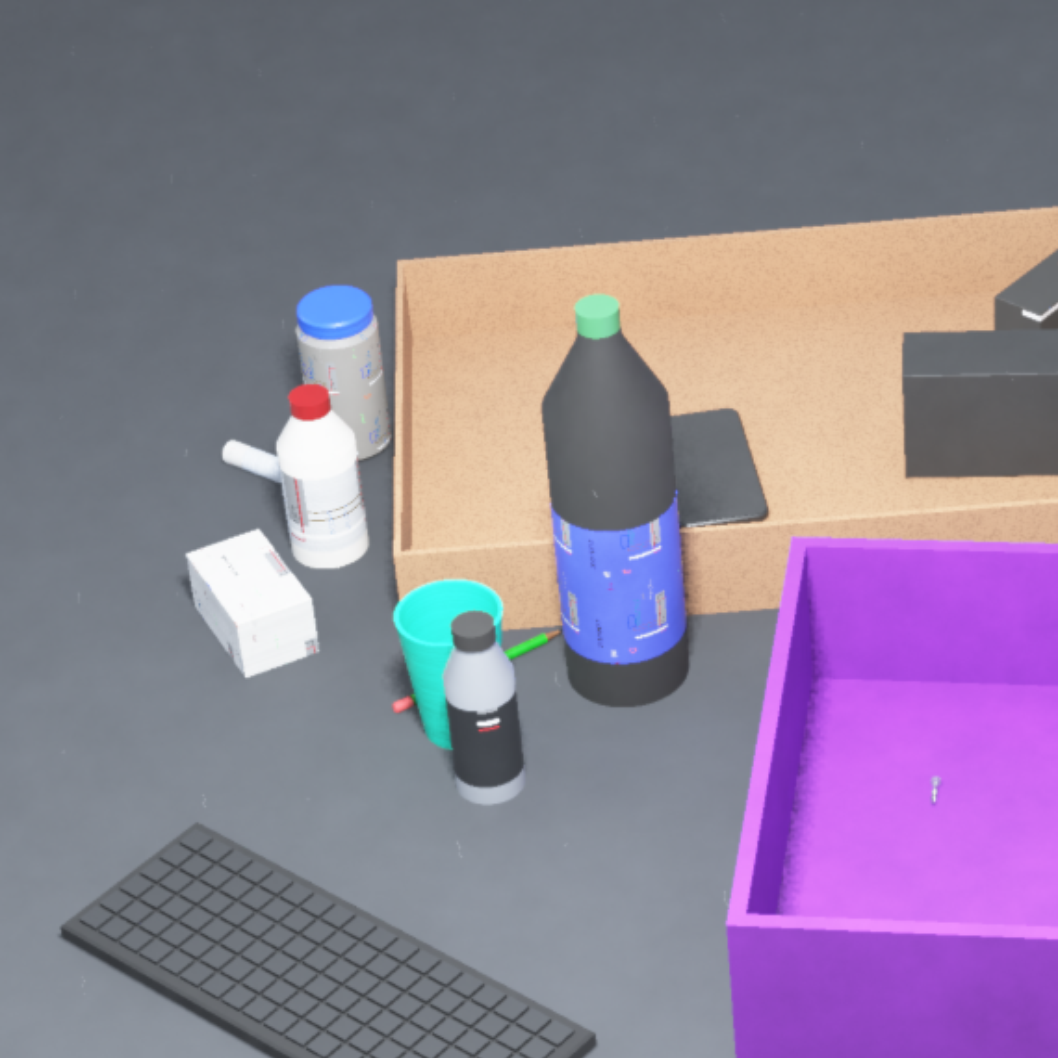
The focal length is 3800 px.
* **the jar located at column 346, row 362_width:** 0.06 meters
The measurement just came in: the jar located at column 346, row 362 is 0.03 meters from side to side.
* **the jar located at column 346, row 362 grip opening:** 0.03 meters
